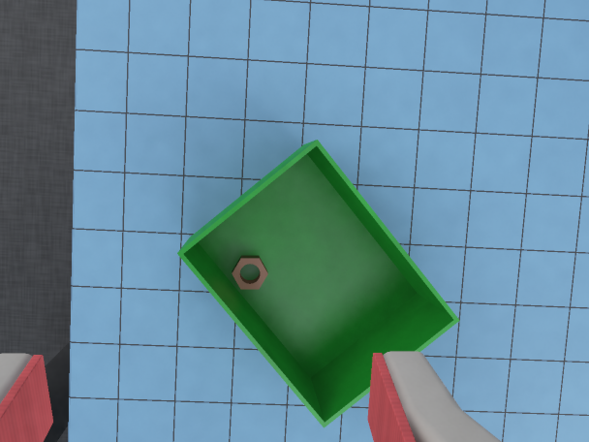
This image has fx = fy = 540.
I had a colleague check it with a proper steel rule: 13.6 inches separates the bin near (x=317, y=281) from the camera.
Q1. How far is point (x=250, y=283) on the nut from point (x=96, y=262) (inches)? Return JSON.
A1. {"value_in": 3.9}

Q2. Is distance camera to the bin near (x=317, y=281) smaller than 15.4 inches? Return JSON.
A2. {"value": true}

